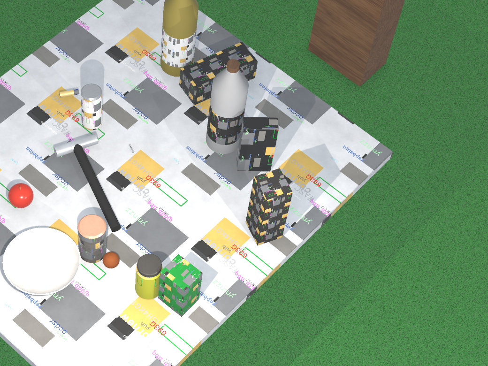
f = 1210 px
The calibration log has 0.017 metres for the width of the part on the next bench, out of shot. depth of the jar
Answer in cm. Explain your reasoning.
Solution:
Physical size ≈ 5.3 cm
Opposite edges: (135, 274), (159, 278)
Size in the image = √((159 − 135)² + (278 − 274)²) = 24 px
Depth = focal length × physical size ÷ size in the image = 1210 × 5.3 ÷ 24 = 267.2 cm
